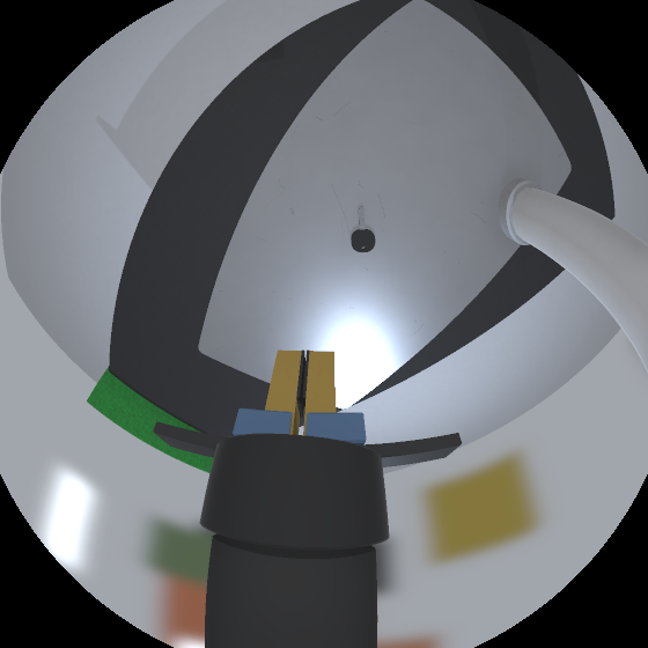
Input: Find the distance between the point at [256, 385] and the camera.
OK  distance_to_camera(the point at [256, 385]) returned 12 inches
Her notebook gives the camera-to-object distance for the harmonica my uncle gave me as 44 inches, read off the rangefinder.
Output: Depth: 12 inches.
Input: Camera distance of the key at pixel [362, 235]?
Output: The camera is 7 inches from the key at pixel [362, 235].
